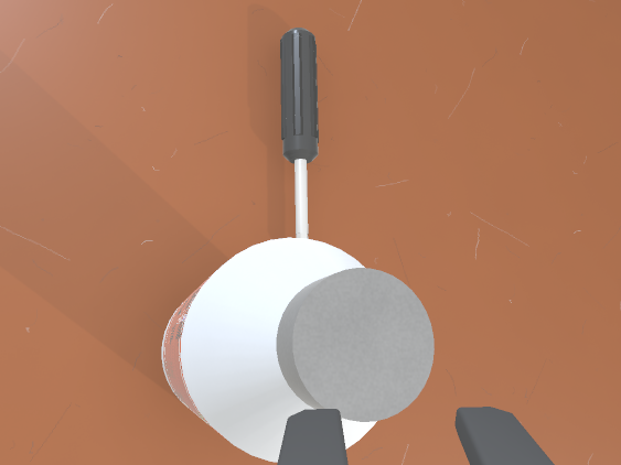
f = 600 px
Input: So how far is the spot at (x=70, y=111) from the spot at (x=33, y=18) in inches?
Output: 1.9 inches
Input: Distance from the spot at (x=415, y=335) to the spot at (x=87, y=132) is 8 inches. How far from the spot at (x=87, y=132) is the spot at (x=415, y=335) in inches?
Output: 8 inches
